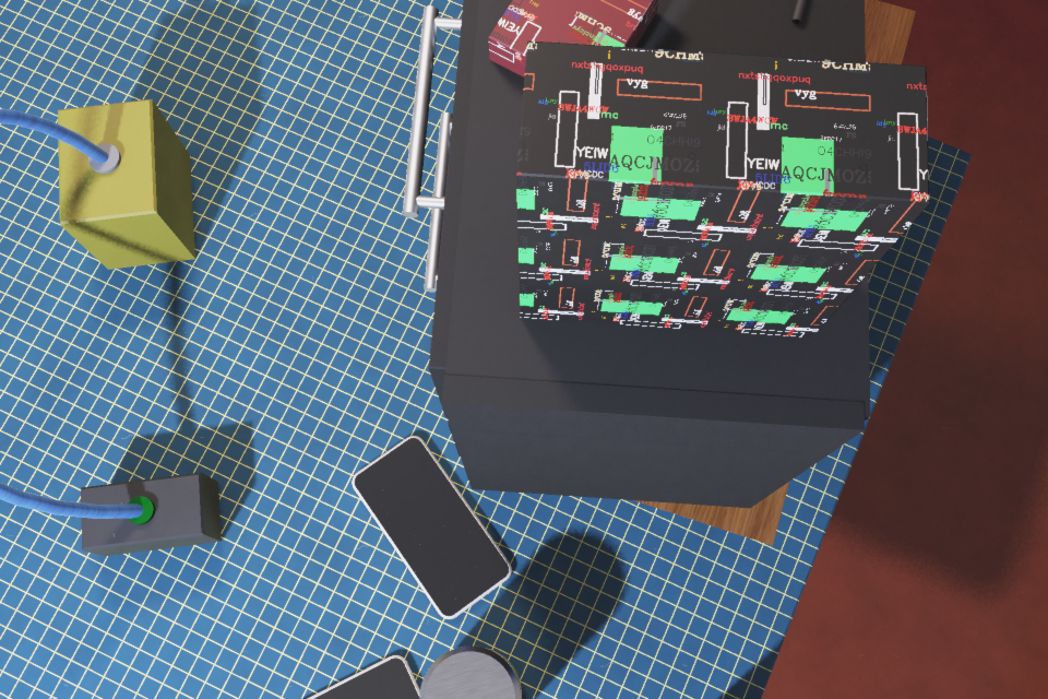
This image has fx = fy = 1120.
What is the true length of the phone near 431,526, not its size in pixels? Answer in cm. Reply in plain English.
My estimate is 14.7 cm.
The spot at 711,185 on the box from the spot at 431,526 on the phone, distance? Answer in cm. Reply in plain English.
Around 55.9 cm.
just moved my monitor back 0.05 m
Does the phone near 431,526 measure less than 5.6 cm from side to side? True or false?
False
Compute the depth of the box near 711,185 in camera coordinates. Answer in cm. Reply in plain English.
Looks like 45.6 cm.
